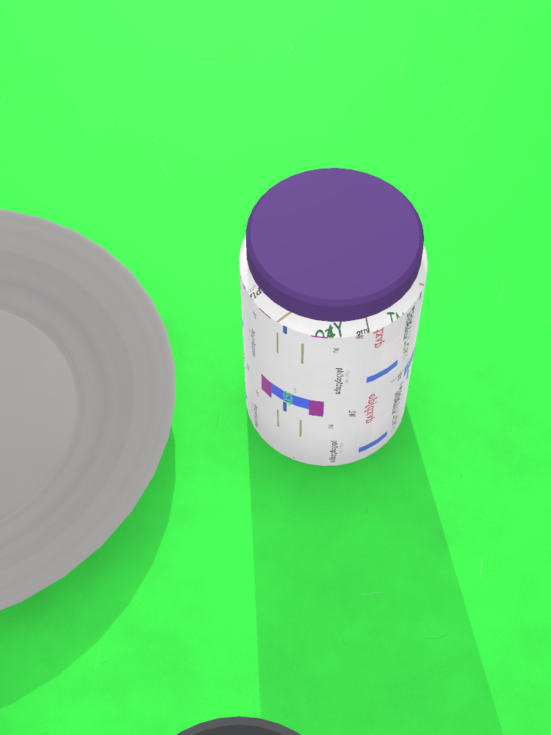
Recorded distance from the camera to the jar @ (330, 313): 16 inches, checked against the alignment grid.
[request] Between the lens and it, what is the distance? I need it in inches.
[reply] 16
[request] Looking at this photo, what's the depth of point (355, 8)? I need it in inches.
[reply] 25.8
